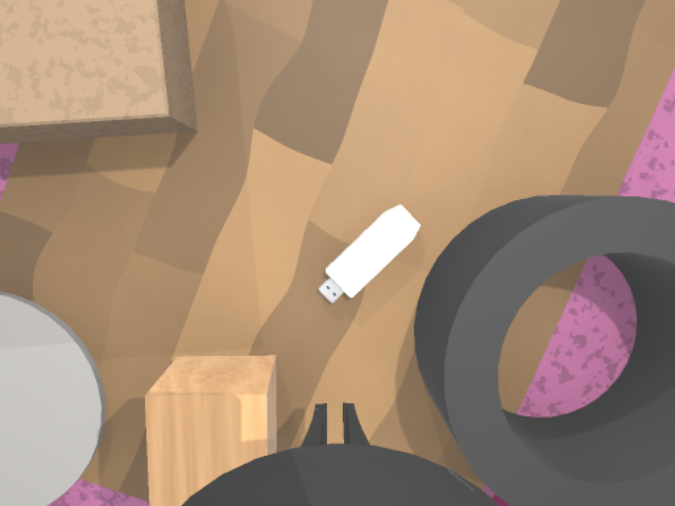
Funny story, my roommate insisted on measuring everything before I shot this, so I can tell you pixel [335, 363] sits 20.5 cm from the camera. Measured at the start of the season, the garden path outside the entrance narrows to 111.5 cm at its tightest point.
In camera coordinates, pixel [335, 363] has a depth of 20.5 cm.
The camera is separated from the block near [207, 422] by 16.5 cm.
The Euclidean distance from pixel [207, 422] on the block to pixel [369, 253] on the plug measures 8.3 cm.
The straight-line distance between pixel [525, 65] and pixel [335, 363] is 13.8 cm.
